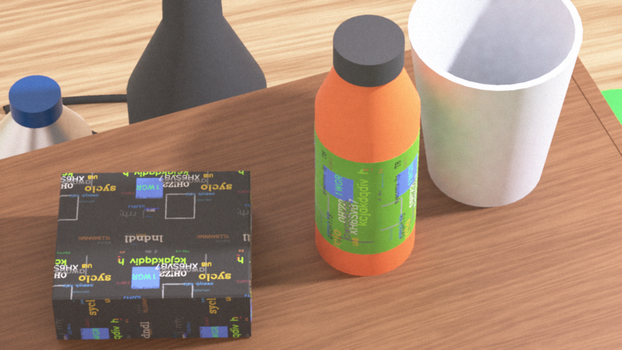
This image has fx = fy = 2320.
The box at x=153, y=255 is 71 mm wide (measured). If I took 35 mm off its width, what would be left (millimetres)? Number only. 36
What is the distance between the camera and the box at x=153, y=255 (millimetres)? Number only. 840
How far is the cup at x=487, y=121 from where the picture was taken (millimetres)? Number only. 843
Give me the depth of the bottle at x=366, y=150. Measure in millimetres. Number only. 814
